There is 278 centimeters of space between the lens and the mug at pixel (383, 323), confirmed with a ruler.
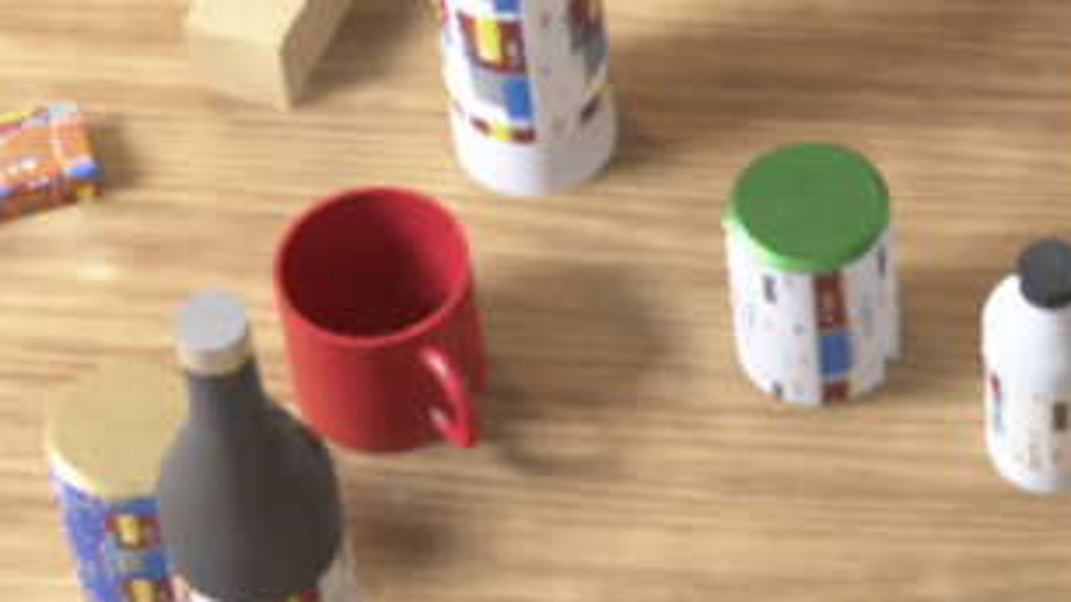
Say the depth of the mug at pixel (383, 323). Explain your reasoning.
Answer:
Distance ~ 278.0 cm (as stated)
Answer: 278.0 cm
